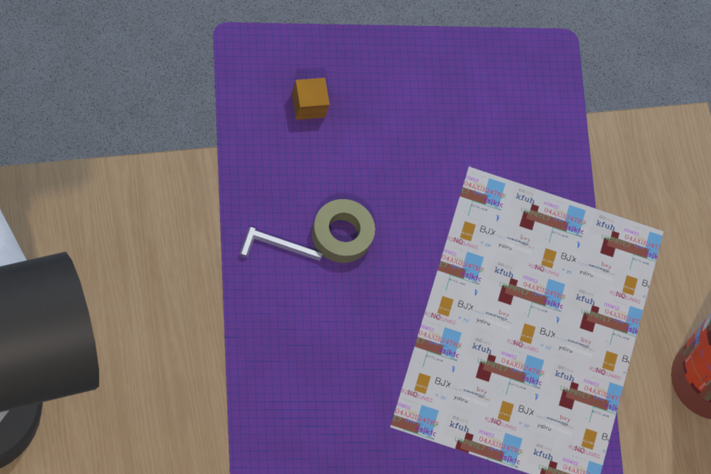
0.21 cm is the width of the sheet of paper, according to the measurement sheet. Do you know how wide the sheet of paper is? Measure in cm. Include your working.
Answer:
0.21 cm can't be right, so I'll go by the picture.
Depth ≈ 235.3 cm
Edge pixels: (429, 300), (629, 360)
Apparent size = √((629 − 429)² + (360 − 300)²) = 209 px
Focal length ≈ 2350 px
True size = depth × apparent size / focal length = 235.3 × 209 / 2350 = 20.9 cm
